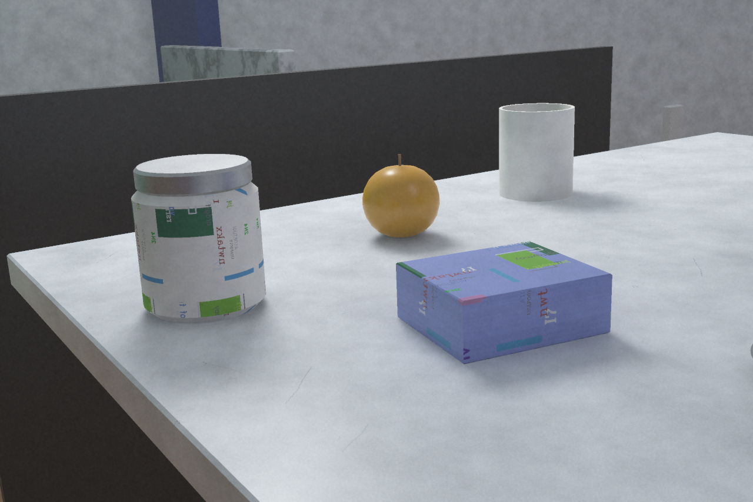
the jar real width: 80 mm
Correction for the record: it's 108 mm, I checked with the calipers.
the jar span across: 108 mm
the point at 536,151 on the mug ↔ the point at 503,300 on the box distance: 543 mm
